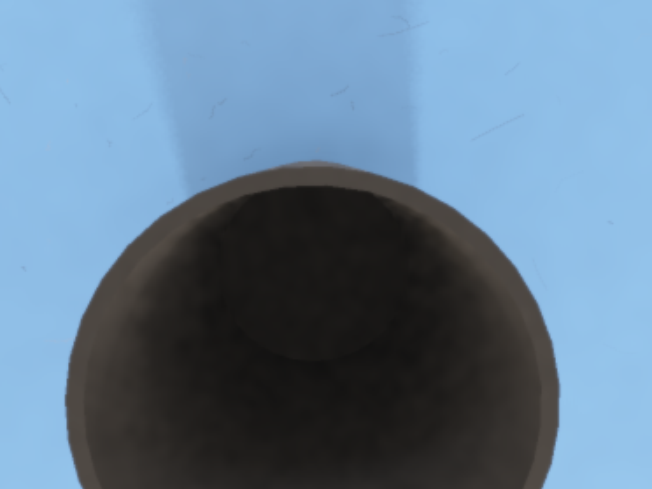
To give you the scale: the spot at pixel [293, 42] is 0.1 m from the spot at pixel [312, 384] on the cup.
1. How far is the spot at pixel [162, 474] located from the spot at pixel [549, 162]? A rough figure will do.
0.15 m
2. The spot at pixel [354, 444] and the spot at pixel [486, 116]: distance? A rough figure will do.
0.11 m
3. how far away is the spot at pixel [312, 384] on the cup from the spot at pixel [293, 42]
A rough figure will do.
0.1 m
